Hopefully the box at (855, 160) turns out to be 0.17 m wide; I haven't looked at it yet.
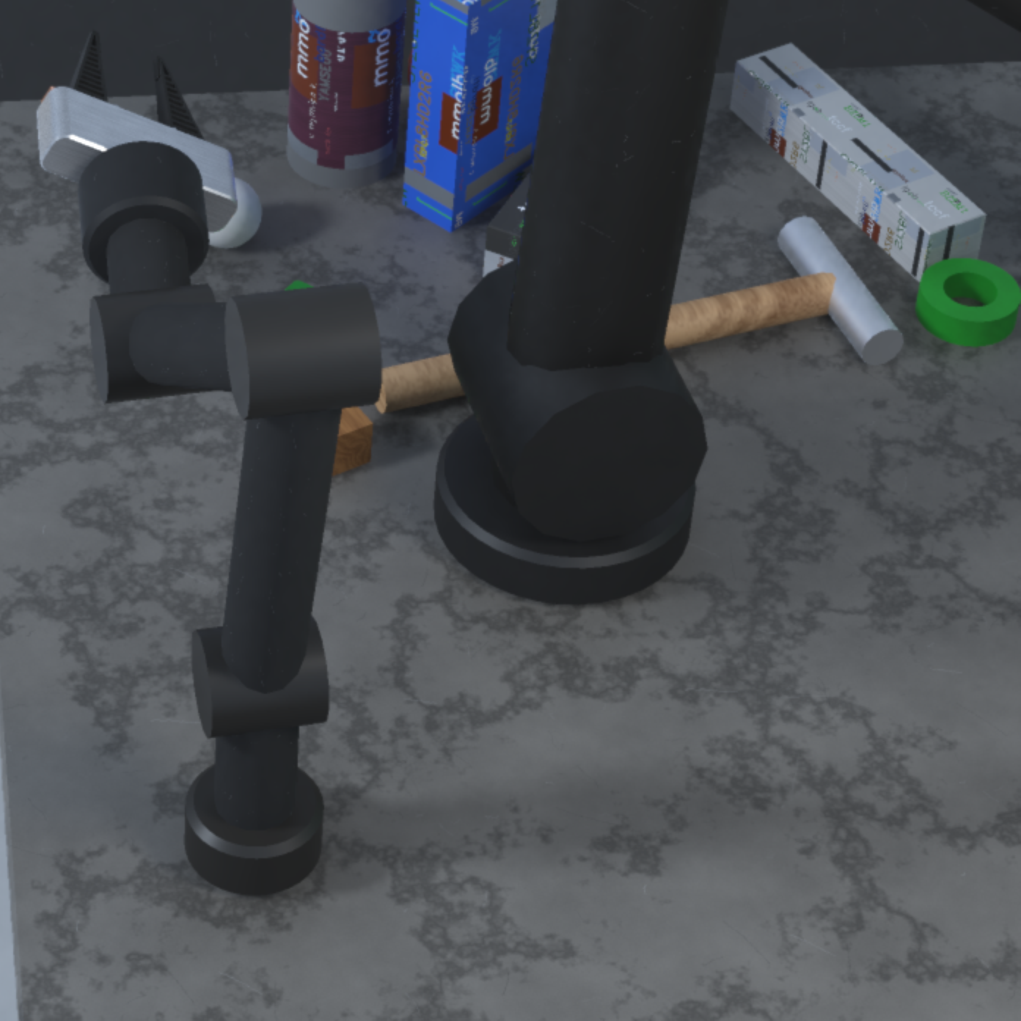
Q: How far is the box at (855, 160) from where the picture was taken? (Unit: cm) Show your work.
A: Real size ≈ 5.5 cm
Opposite edges: (825, 195), (886, 127)
Size in pixels = √((886 − 825)² + (195 − 127)²) = 91 px
Focal length ≈ 3630 px
Depth = focal length × real size / size in pixels = 3630 × 5.5 / 91 = 219.4 cm
